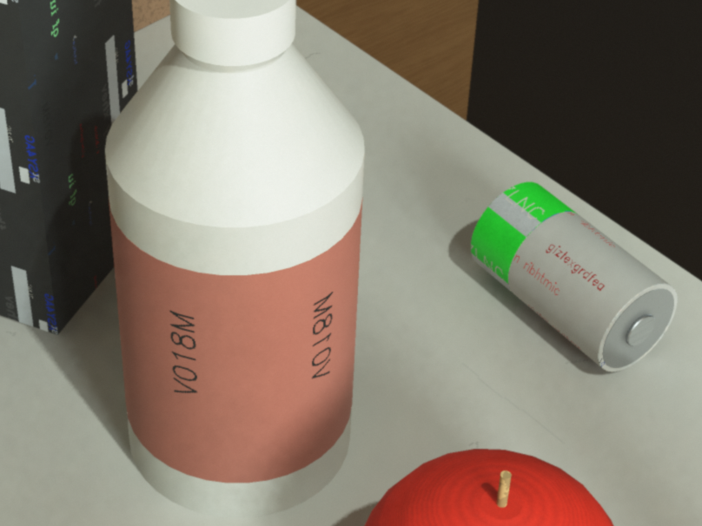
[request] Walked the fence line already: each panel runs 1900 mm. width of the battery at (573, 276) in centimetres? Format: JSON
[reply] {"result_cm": 3.2}
